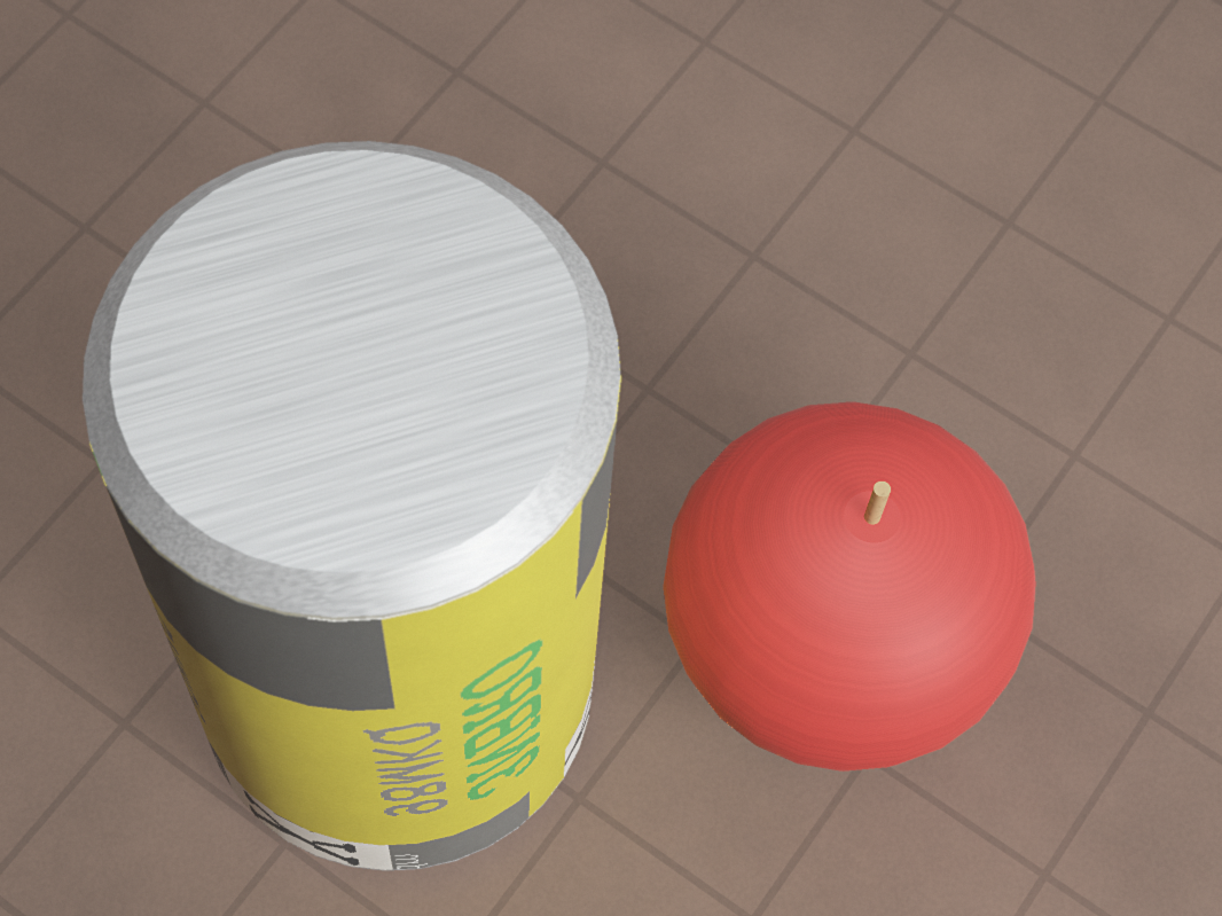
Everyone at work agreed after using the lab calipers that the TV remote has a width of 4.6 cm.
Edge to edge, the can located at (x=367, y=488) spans 6.5 cm.
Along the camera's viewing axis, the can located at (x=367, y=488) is 26.1 cm out.
